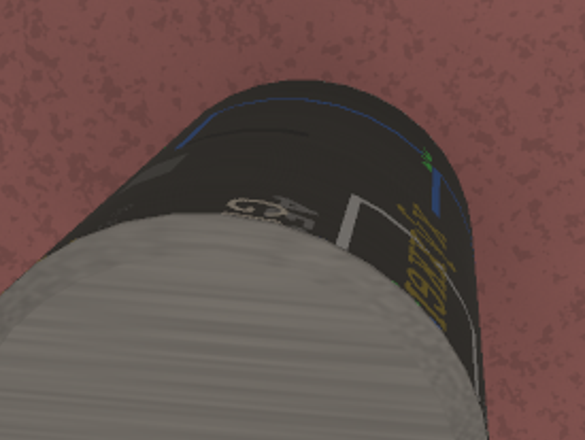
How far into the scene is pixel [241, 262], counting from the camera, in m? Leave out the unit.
0.129
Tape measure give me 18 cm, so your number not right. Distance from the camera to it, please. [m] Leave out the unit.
0.18
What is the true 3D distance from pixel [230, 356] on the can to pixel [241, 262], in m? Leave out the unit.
0.018
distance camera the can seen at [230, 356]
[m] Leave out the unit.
0.185
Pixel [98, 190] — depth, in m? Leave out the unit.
0.345
